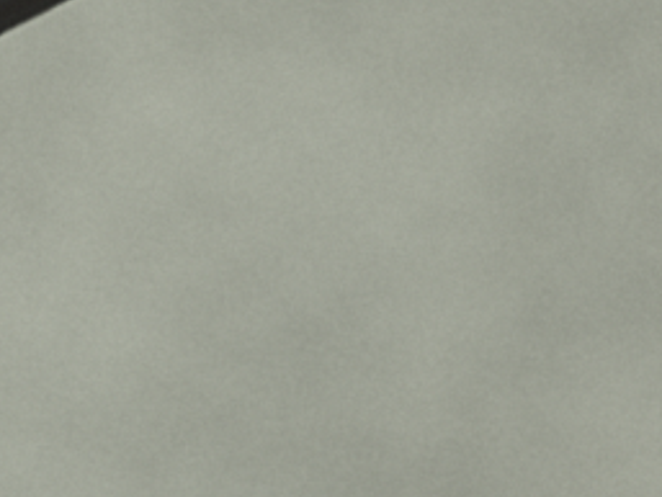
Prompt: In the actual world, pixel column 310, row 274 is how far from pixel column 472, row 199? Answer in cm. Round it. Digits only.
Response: 3

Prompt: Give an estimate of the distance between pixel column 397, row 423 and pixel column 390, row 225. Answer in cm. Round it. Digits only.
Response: 4

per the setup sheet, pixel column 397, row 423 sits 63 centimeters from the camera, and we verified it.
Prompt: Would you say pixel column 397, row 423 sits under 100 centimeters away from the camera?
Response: yes

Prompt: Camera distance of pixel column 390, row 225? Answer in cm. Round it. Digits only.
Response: 65

